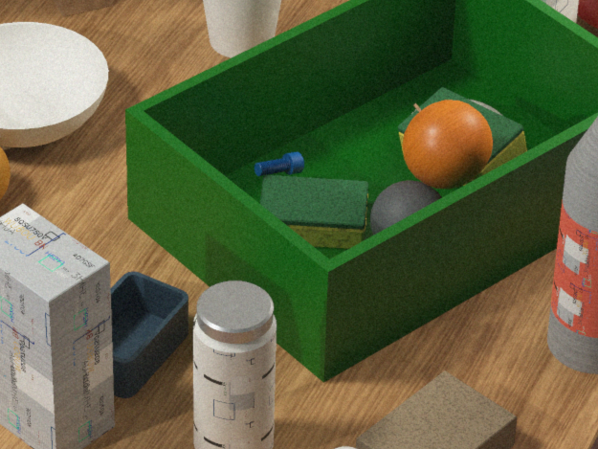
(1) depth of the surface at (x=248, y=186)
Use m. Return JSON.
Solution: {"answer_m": 2.38}
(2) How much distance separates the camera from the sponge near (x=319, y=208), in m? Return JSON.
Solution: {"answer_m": 2.31}
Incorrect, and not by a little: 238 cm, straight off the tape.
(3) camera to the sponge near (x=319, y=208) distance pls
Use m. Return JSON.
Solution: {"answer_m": 2.38}
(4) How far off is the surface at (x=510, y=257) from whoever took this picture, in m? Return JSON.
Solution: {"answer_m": 2.35}
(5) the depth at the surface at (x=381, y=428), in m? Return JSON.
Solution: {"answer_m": 2.18}
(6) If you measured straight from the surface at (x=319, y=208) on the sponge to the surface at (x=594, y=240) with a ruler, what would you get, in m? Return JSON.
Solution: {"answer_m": 0.29}
